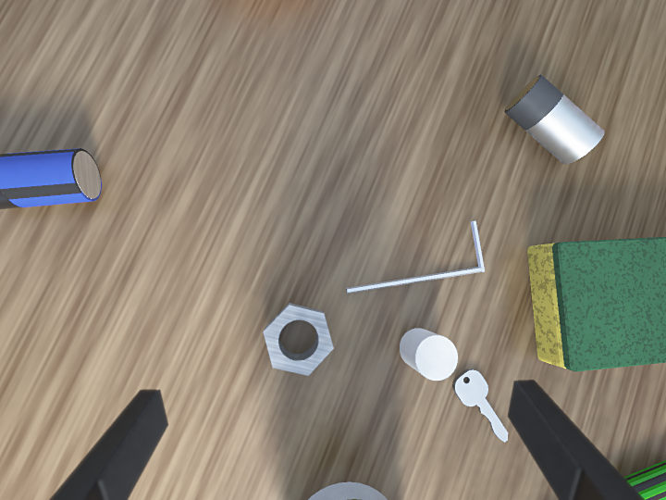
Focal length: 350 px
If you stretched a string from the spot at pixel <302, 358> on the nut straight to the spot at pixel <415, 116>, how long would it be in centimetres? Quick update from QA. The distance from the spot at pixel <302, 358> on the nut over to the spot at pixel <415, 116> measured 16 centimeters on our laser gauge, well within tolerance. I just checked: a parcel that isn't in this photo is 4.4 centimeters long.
16 centimeters
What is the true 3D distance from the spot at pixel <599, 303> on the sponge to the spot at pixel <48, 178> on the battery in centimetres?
29 centimeters
